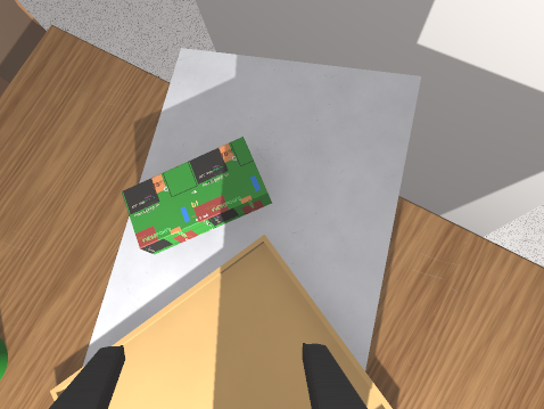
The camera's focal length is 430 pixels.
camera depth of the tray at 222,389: 15.7 in
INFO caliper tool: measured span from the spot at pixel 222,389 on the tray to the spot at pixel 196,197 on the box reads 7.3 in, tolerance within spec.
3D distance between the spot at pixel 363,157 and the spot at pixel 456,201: 25.2 in
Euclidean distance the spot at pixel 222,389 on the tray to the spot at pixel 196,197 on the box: 7.3 in
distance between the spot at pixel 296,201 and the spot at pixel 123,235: 7.5 in
